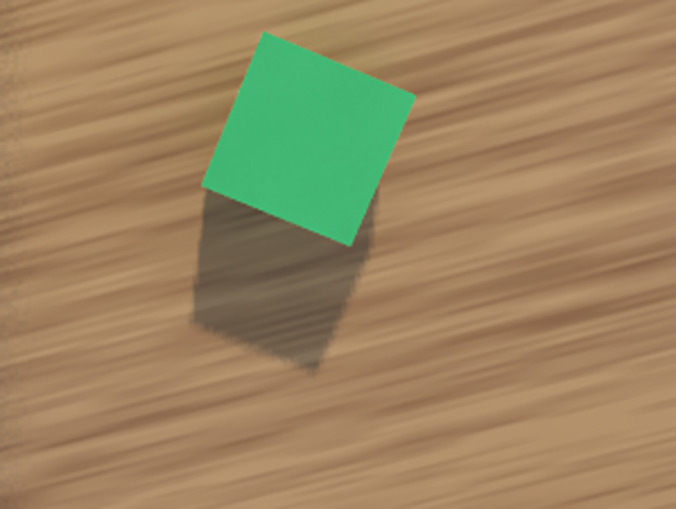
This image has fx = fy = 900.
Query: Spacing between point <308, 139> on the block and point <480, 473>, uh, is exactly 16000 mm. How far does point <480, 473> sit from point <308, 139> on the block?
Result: It looks closer to 94 mm, so I'd double-check that 16000 mm.
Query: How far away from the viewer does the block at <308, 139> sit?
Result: 162 mm
